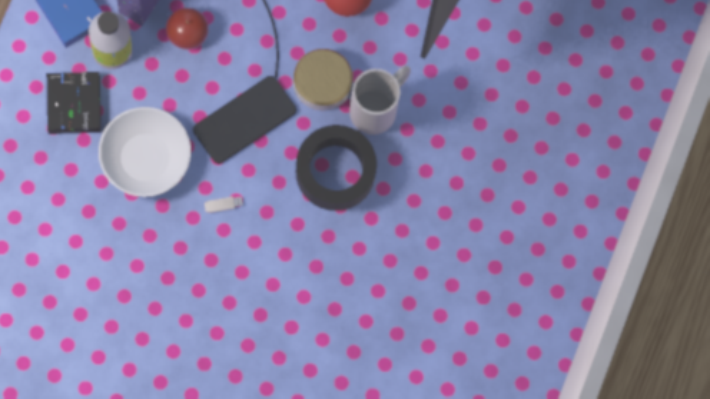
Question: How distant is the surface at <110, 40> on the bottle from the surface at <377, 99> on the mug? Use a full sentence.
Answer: The segment joining the surface at <377, 99> on the mug and the surface at <110, 40> on the bottle has a length of 0.4 m.

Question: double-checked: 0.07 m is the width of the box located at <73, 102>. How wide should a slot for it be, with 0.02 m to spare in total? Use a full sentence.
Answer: Going by the figure you gave, it's 0.09 m.

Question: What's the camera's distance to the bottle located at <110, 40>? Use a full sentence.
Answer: Seen from the camera, the bottle located at <110, 40> lies at a depth of 4.01 m.

